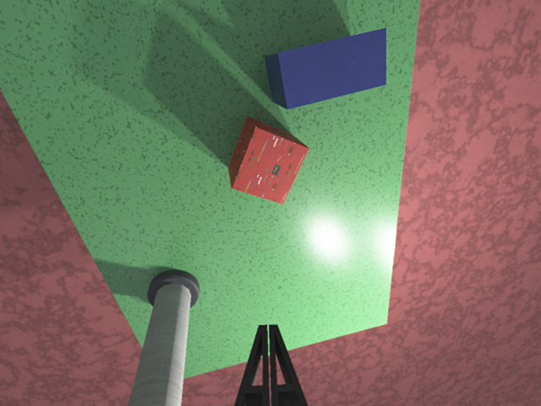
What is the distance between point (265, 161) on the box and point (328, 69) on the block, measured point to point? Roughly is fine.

13 centimeters.

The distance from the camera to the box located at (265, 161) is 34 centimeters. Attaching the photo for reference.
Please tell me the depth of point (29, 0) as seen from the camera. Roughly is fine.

30 centimeters.

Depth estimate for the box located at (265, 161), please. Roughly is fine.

34 centimeters.

